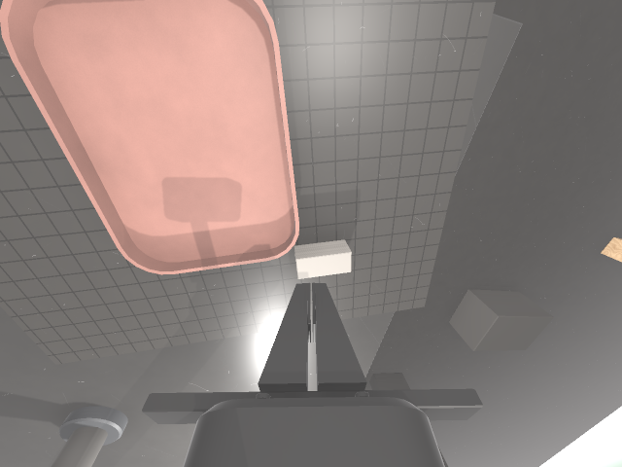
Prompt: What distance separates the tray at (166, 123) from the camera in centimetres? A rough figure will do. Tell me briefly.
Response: Relative to the camera, the tray at (166, 123) sits at a depth of 21 cm.

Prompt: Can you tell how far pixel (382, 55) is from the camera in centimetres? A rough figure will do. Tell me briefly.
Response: The range from the camera to pixel (382, 55) is 21 cm.

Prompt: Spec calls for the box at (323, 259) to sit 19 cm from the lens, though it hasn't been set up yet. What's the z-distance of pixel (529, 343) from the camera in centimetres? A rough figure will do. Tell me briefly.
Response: In camera coordinates, pixel (529, 343) has a depth of 141 cm.

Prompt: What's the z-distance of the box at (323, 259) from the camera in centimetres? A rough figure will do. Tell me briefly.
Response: The box at (323, 259) is at a depth of 27 cm.

